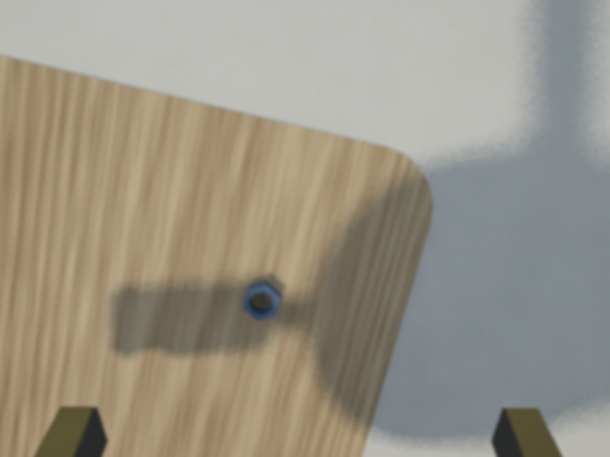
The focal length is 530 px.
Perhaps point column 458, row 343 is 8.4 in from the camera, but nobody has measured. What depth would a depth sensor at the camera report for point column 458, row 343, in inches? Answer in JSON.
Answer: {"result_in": 6.3}
